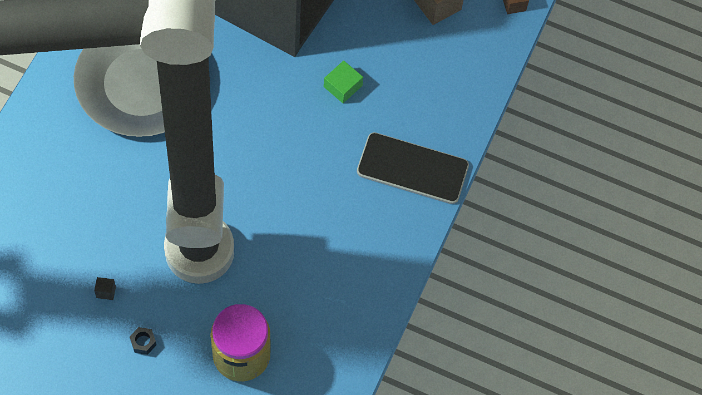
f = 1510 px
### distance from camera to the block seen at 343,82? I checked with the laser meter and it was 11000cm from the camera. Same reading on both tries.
About 226cm, going by the photo. Is 11000cm a typo?

